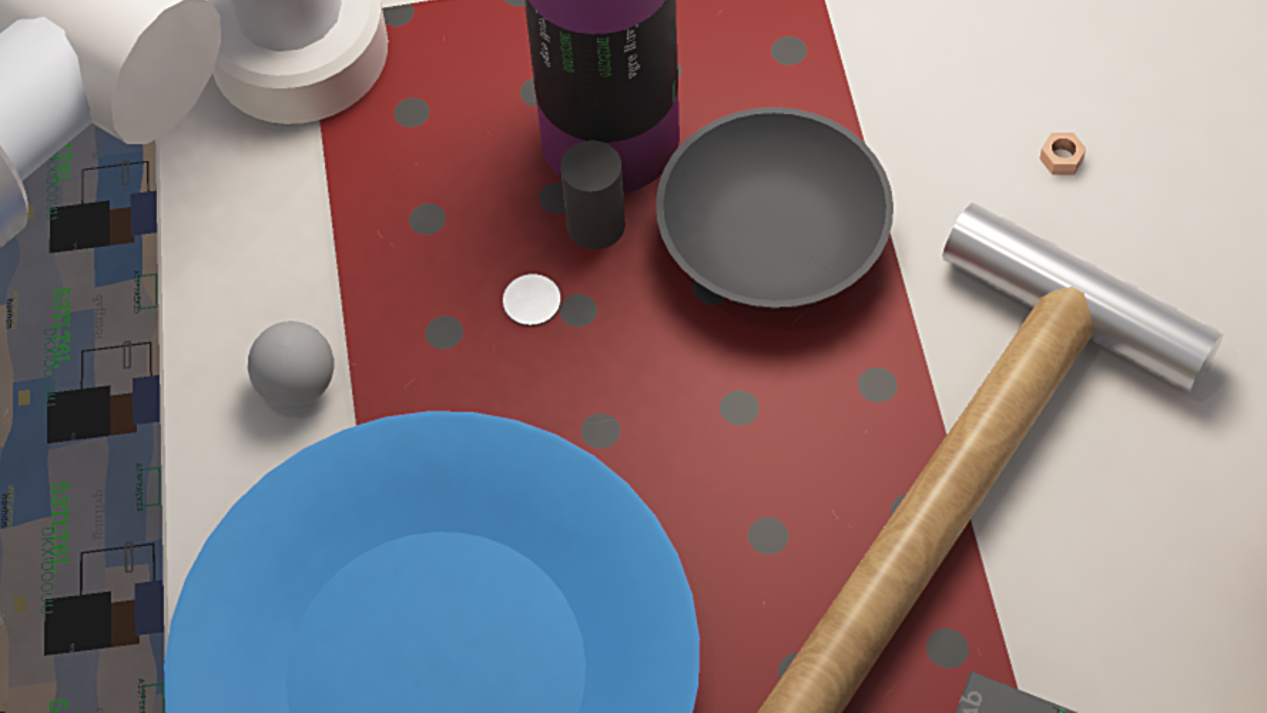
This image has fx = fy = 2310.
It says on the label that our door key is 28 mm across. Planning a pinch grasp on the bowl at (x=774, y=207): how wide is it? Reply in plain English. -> I'd estimate 96 mm.
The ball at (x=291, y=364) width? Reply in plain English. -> roughly 33 mm
